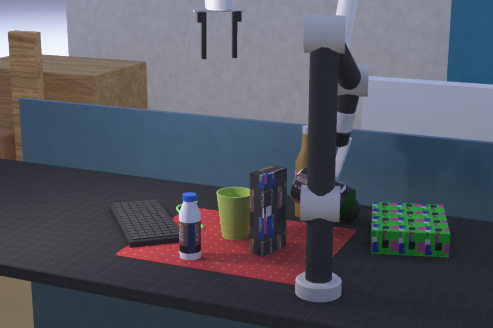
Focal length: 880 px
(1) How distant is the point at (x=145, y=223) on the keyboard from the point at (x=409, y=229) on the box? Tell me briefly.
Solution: approx 63 centimetres
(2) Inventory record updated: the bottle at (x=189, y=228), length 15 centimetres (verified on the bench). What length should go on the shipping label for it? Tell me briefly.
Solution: 15 centimetres.
